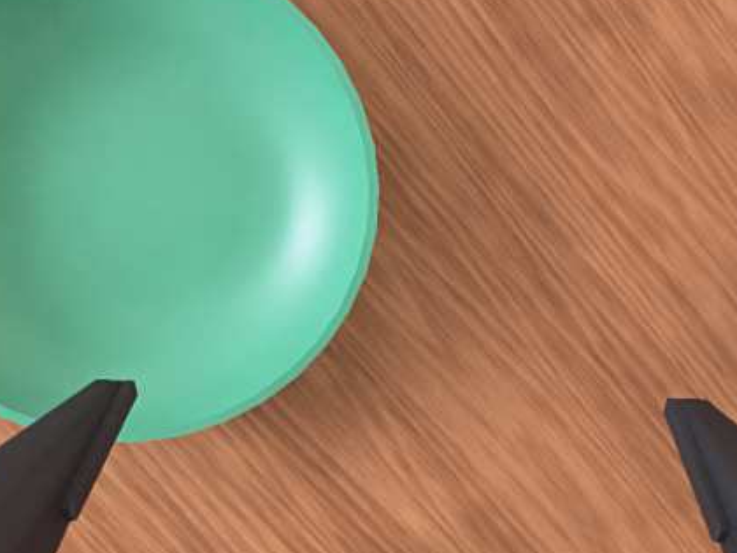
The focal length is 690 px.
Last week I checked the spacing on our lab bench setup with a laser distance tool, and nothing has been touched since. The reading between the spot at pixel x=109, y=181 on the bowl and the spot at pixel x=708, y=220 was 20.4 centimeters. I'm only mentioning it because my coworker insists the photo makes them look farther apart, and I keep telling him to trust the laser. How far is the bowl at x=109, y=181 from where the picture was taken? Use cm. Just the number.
22.1
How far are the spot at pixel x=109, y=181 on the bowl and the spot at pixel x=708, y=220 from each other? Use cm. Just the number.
20.4
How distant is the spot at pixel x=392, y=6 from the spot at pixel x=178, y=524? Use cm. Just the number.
18.8
